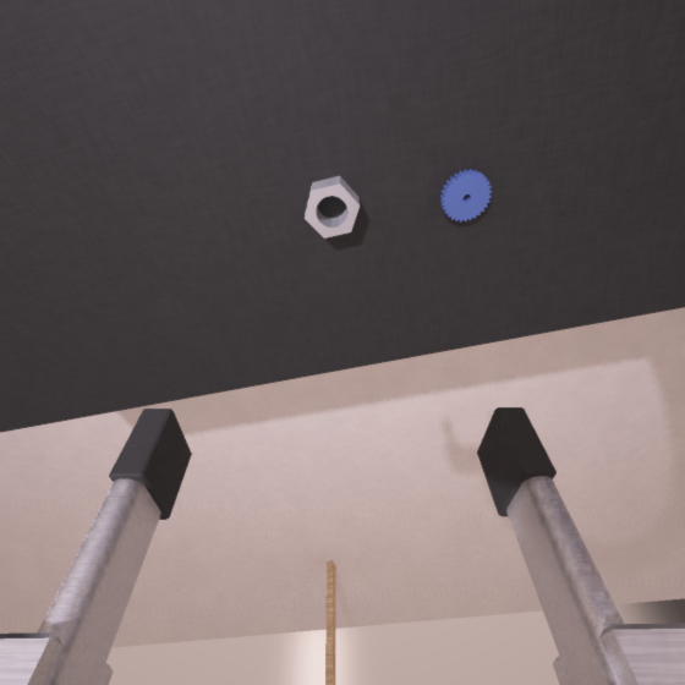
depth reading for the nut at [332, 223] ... 29.8cm
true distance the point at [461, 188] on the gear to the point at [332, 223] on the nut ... 10.5cm
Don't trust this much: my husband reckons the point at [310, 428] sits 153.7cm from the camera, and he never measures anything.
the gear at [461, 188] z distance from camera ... 28.6cm
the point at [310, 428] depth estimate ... 164cm
